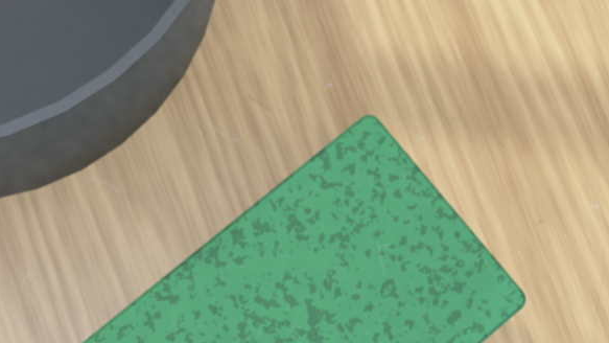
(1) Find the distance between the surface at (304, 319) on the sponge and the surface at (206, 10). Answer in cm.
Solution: 9.2
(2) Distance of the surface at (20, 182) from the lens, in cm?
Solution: 46.3
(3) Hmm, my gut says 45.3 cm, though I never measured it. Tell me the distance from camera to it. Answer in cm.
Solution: 46.3
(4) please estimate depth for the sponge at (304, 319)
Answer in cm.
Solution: 44.5
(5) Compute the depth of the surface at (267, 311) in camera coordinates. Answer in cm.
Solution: 44.4
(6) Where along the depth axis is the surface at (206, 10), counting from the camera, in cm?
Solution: 45.7
